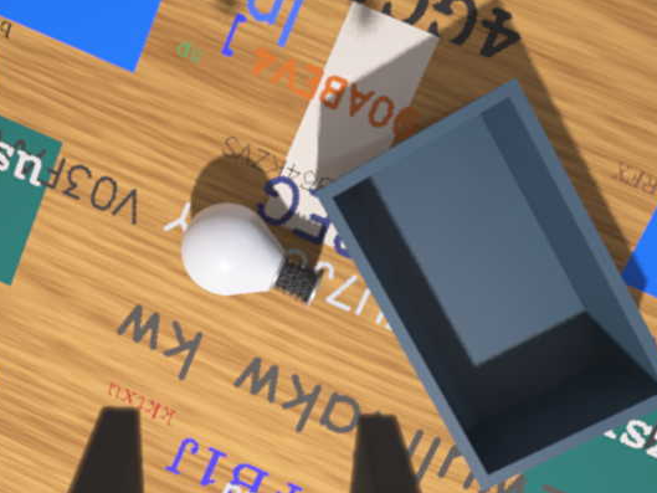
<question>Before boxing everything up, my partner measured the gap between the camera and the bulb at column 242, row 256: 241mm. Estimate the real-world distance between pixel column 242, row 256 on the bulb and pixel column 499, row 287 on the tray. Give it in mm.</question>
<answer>115mm</answer>
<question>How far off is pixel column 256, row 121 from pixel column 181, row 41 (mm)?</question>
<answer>48mm</answer>
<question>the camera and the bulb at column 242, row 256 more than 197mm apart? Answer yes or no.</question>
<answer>Yes</answer>
